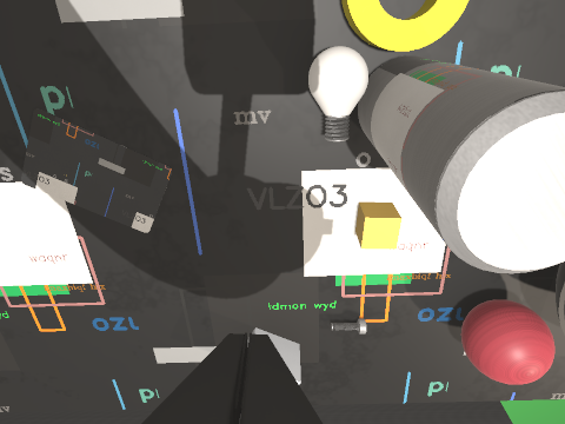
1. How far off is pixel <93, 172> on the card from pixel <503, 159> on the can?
Approx. 22.8cm
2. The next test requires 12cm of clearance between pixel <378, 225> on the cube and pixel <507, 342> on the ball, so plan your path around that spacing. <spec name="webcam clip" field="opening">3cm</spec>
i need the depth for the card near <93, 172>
Approx. 23.5cm
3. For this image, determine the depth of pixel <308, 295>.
Approx. 27.9cm
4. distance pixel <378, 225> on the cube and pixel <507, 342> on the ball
Approx. 11.5cm
